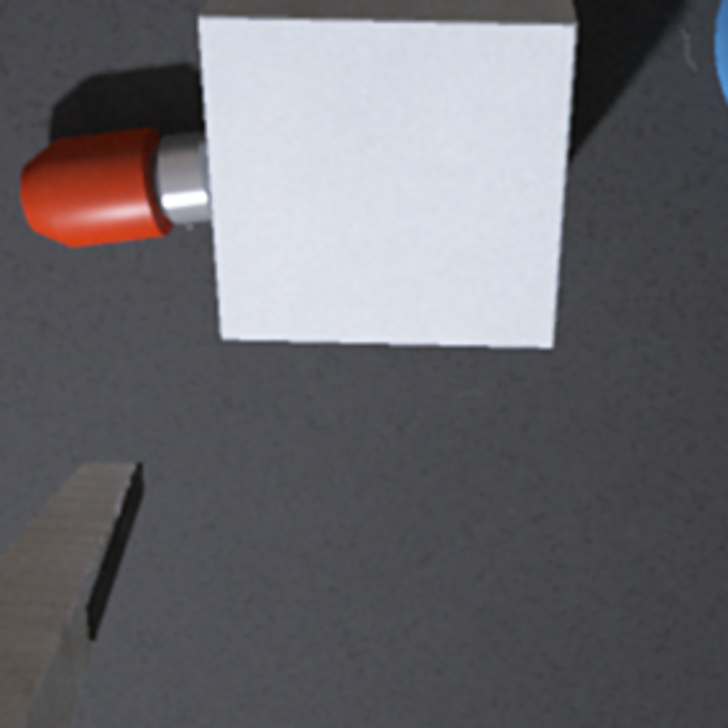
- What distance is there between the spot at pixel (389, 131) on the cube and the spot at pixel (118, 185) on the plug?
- They're about 7.3 cm apart.
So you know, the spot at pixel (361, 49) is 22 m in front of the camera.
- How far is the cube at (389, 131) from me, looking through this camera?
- 22.3 cm, roughly.
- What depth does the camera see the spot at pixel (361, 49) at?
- 22 m can't be right. It looks like about 21.6 cm.
